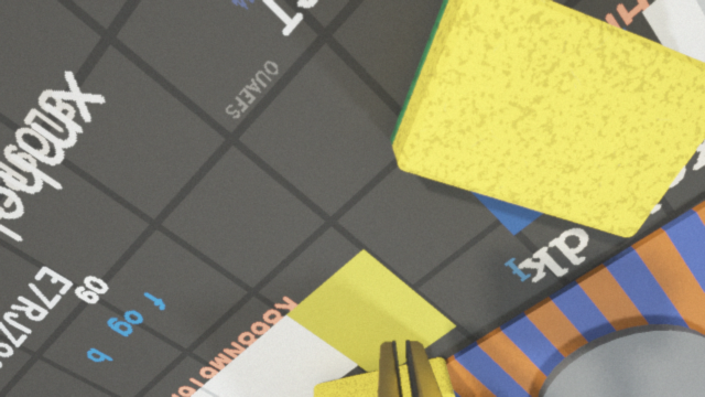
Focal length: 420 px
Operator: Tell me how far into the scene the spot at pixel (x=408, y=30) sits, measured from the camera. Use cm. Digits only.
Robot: 13
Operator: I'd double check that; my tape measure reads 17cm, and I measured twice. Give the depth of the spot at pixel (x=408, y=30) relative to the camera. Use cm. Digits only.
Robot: 17
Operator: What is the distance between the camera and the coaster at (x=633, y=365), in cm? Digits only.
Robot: 25
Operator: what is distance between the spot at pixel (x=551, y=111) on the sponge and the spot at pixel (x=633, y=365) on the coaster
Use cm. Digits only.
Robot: 19
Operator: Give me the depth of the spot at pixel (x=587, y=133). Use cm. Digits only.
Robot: 16
